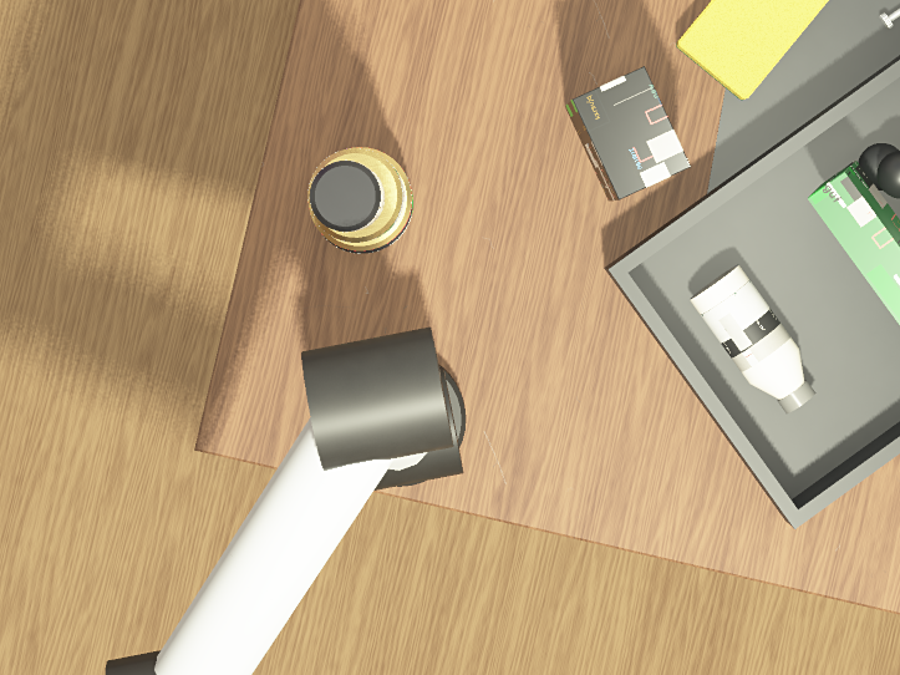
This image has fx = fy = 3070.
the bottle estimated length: 0.4 feet.
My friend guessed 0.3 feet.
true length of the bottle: 0.4 feet.
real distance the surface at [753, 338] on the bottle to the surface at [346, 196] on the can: 1.4 feet.
